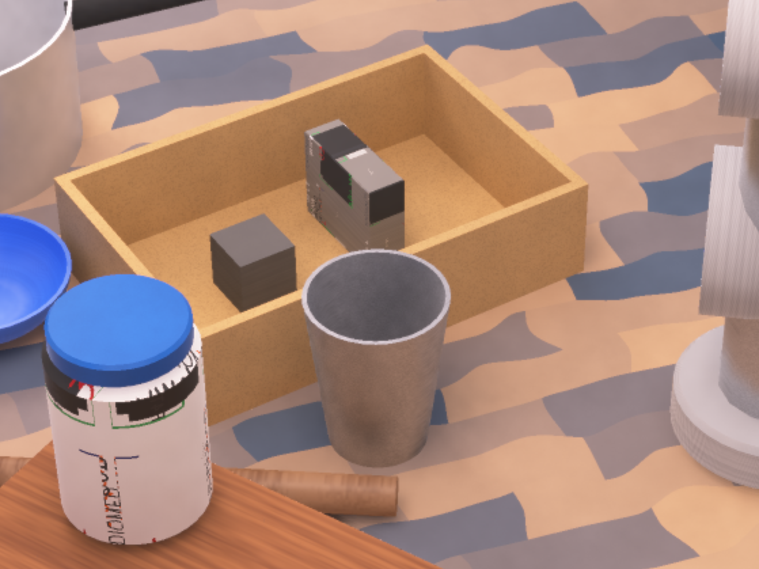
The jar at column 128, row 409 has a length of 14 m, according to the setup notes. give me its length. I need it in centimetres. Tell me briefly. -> That 14 m doesn't fit this picture. I'd estimate 14.3 cm.
